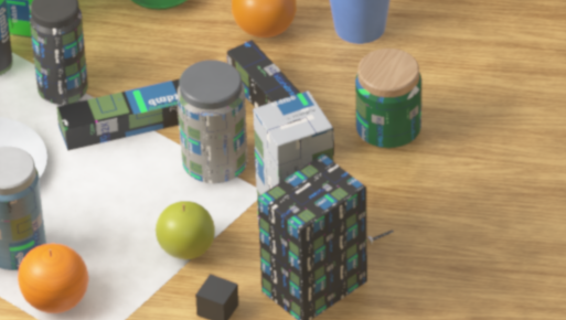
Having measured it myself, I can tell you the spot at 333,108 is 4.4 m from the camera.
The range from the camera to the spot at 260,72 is 4.38 m.
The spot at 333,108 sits 4.4 m from the camera.
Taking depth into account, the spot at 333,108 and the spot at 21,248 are 0.5 m apart.
